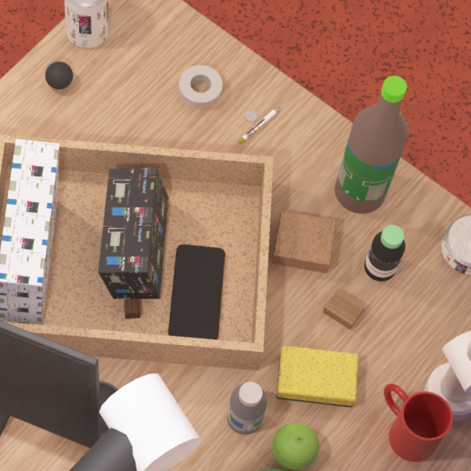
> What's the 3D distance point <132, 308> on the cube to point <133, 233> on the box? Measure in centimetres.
around 11 cm
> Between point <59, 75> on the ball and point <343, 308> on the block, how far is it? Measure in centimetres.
around 55 cm
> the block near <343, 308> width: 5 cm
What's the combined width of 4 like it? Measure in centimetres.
20 cm
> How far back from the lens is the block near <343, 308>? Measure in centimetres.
around 220 cm
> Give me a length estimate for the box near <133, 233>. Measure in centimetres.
around 20 cm
